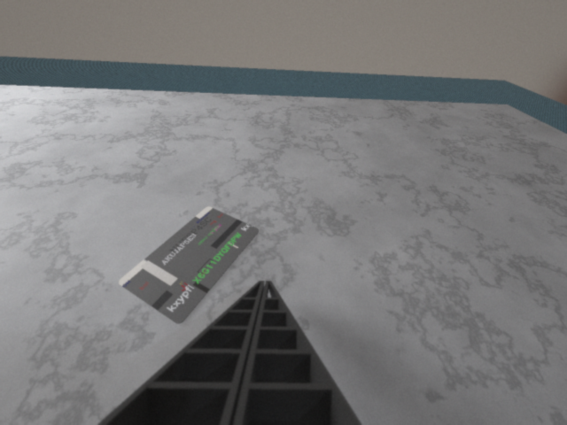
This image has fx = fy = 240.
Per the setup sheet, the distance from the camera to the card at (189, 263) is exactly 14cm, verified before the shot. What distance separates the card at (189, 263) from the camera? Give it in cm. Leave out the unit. 14
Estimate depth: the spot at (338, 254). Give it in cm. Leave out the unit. 15.2
